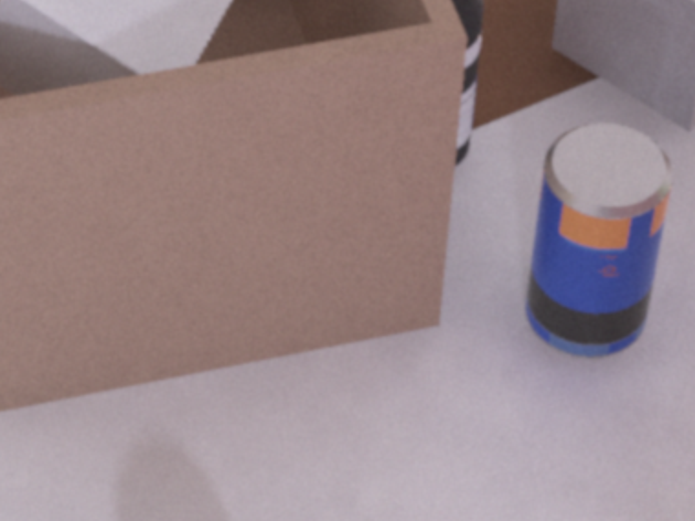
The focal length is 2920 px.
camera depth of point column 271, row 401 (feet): 5
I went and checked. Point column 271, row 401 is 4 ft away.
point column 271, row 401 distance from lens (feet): 4
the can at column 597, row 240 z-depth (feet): 4
